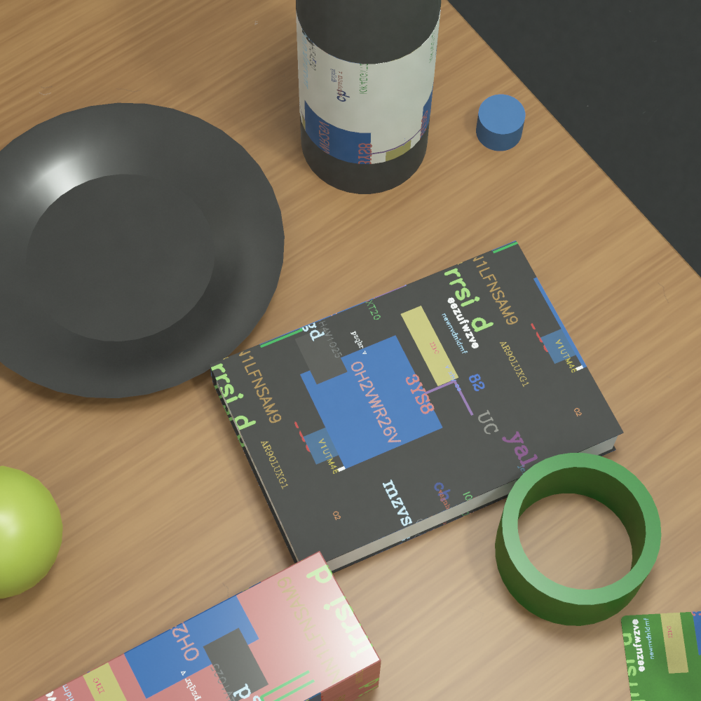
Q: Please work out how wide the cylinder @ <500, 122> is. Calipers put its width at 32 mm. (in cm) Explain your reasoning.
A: True size ≈ 3.2 cm (given)
So the width is 3.2 cm.
